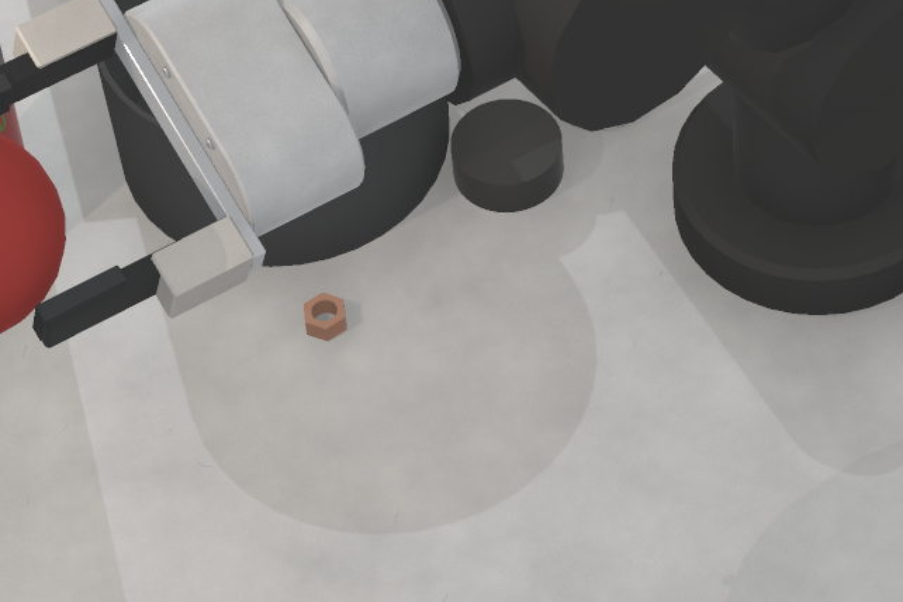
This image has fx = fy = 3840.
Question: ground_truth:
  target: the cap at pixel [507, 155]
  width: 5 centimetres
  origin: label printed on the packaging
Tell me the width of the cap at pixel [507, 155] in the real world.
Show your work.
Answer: Actual size = 5.0 cm, as given
No estimate is needed, so the answer is 5.0 cm.
